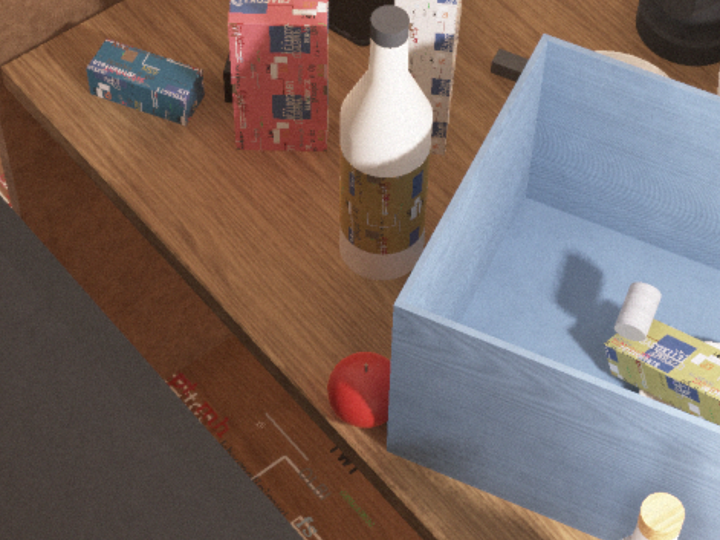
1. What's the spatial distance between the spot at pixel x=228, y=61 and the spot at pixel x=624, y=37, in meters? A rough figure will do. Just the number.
0.4
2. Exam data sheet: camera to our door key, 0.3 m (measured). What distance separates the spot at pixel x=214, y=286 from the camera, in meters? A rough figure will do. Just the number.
1.6
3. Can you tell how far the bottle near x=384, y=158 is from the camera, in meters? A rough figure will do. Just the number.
1.5
